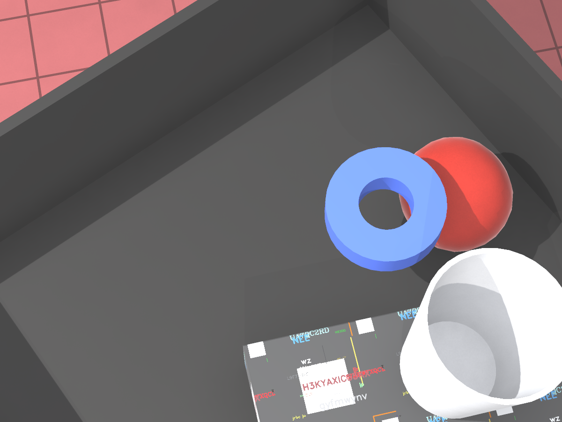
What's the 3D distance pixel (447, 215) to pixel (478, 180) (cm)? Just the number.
2.8
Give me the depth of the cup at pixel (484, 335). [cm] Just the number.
78.4
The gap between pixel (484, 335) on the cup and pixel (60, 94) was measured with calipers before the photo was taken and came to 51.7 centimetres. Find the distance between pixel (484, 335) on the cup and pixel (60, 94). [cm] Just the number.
51.7
